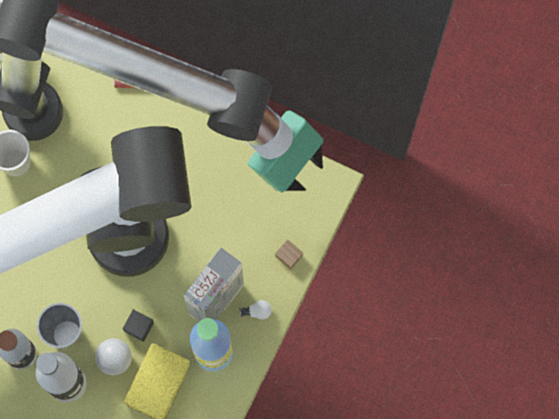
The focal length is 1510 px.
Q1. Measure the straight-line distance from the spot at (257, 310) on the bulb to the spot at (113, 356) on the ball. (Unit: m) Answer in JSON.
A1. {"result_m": 0.24}

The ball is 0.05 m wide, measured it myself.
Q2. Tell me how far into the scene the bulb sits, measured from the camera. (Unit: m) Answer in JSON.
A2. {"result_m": 2.15}

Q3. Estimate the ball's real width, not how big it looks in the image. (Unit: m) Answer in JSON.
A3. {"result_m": 0.05}

